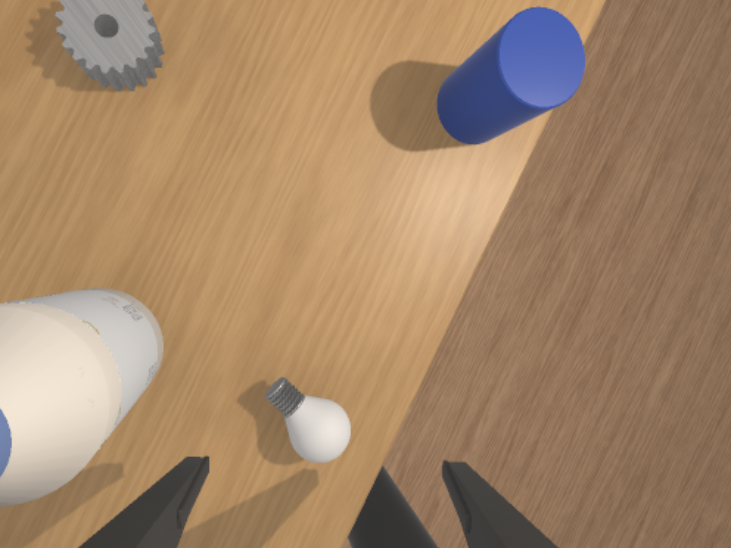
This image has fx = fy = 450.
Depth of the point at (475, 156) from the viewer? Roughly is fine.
10 inches
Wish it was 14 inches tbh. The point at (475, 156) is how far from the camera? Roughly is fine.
10 inches
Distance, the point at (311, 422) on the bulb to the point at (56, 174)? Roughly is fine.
6 inches
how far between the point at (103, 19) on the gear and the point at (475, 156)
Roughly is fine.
7 inches
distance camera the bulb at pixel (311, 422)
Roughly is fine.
8 inches
